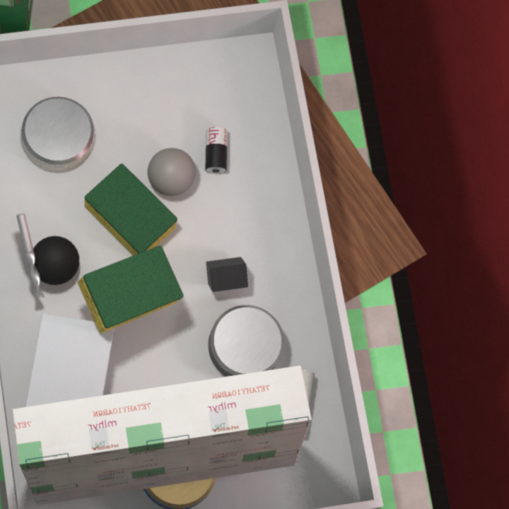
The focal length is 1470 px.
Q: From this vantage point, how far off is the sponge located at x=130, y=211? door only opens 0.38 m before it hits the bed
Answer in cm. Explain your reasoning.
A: True size ~ 6.7 cm
Endpoints: (110, 232), (150, 191)
Apparent size = sqrt((150 - 110)**2 + (232 - 191)**2) = 57 px
Depth = focal length * true size / apparent size = 1470 * 6.7 / 57 = 172.8 cm
